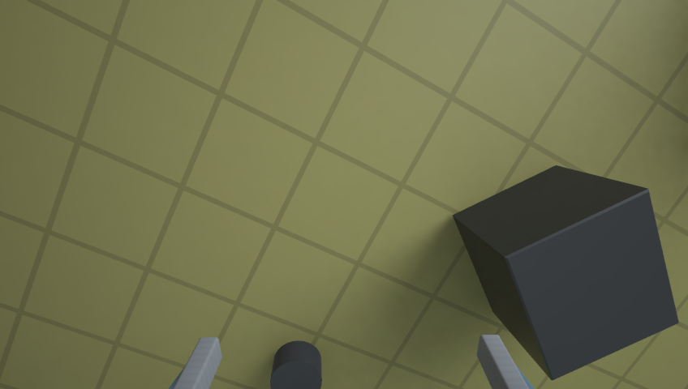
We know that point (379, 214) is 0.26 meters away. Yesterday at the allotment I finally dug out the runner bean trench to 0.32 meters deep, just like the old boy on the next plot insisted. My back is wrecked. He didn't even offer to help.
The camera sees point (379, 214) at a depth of 0.26 meters.
